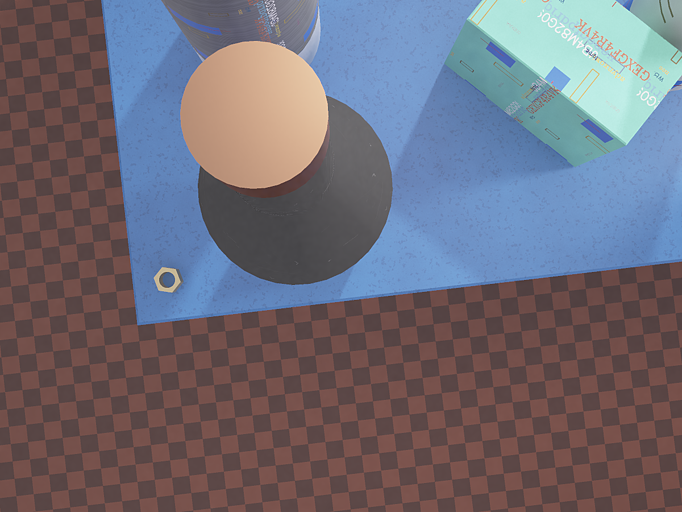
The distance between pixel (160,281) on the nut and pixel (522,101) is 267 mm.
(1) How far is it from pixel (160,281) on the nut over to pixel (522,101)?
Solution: 267 mm.
